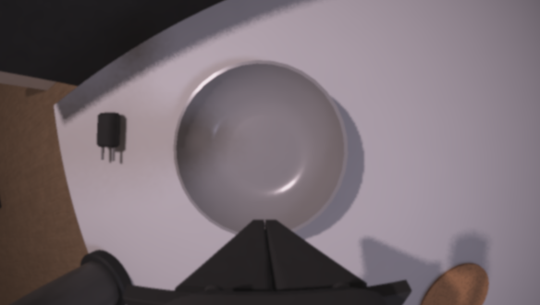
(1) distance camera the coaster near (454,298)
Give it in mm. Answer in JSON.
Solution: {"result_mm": 208}
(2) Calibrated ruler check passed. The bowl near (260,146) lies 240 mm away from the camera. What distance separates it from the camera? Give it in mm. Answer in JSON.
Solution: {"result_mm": 240}
